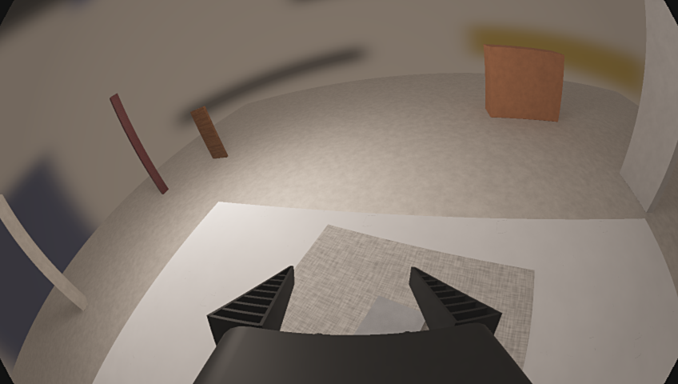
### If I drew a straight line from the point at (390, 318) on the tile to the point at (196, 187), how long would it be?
255.6 cm

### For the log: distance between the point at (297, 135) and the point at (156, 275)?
200.1 cm

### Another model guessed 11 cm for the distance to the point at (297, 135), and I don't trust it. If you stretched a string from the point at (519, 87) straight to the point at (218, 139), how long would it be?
330.5 cm

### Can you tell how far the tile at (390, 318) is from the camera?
27 cm

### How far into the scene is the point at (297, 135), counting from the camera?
258 cm

